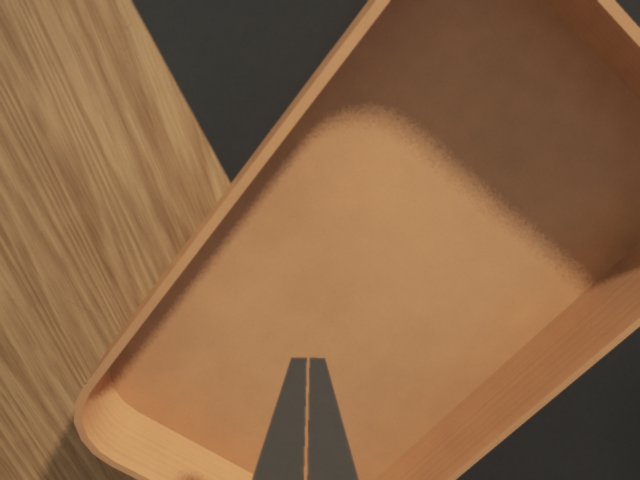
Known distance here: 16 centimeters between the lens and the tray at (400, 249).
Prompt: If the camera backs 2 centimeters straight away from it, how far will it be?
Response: 18 centimeters

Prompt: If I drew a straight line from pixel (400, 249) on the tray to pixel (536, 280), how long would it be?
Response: About 4.9 centimeters

